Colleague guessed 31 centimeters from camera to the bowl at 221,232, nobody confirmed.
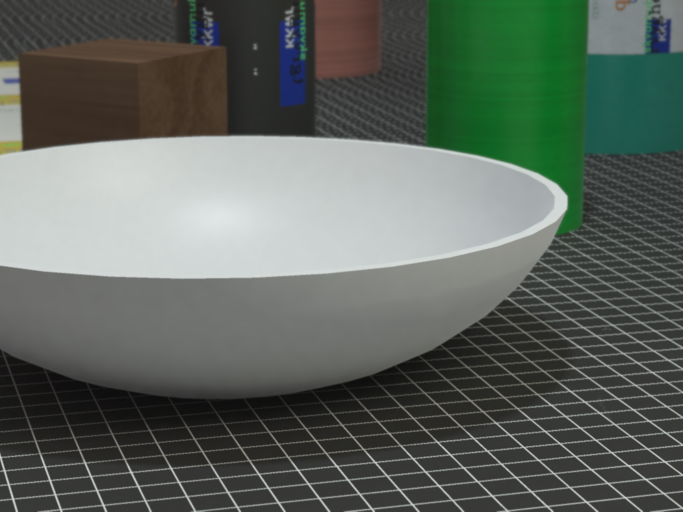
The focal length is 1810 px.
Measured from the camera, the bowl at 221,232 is 51 centimeters away.
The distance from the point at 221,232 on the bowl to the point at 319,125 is 29 centimeters.
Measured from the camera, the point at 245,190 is 52 centimeters away.
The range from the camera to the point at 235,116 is 66 centimeters.
